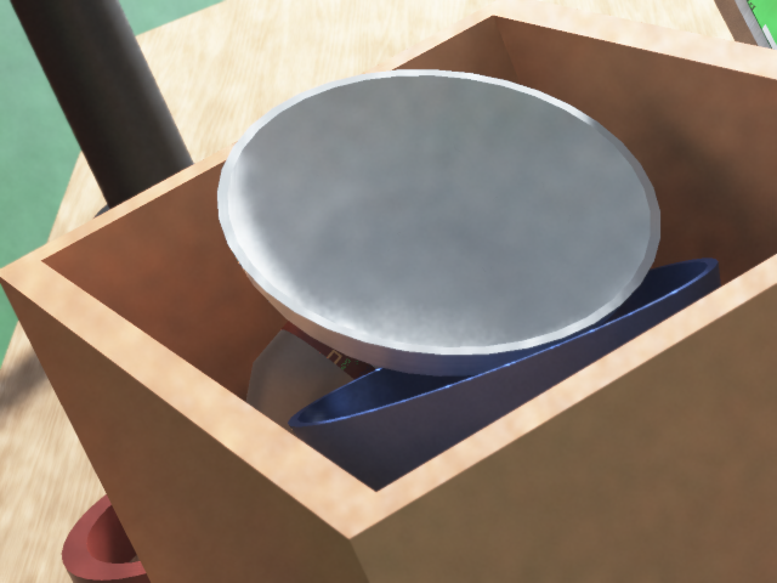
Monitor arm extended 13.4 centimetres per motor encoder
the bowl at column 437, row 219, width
12.7 centimetres

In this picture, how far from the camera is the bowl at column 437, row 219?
76.8 centimetres

